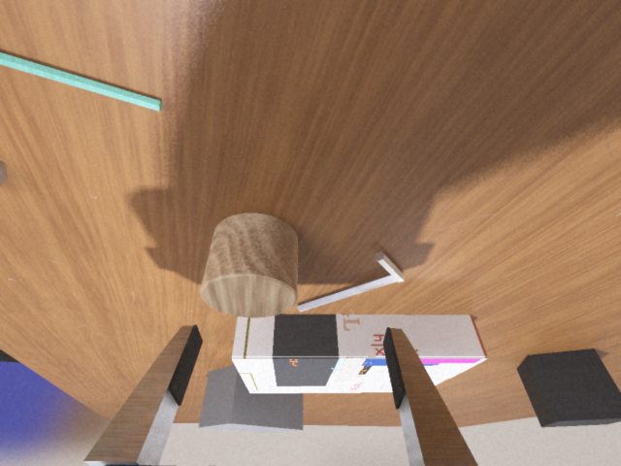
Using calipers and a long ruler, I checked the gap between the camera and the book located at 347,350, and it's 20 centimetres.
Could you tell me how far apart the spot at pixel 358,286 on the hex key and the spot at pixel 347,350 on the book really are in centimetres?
5.4
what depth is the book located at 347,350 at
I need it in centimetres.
20
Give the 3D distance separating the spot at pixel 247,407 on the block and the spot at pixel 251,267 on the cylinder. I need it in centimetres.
26
